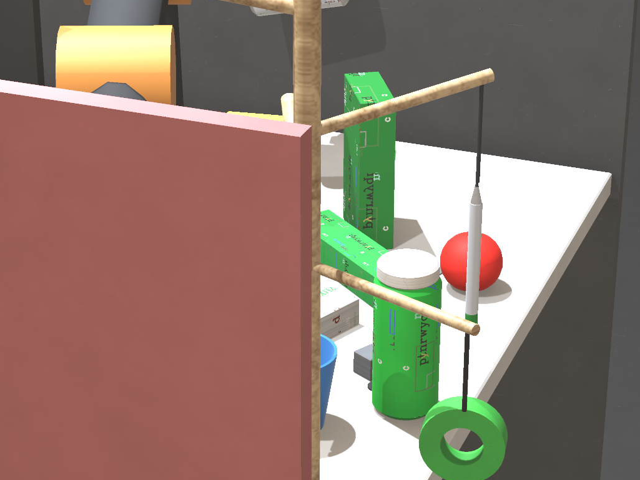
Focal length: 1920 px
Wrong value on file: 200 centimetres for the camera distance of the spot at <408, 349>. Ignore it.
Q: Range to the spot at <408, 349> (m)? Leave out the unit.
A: 1.73
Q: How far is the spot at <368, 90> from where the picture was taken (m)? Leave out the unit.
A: 2.04
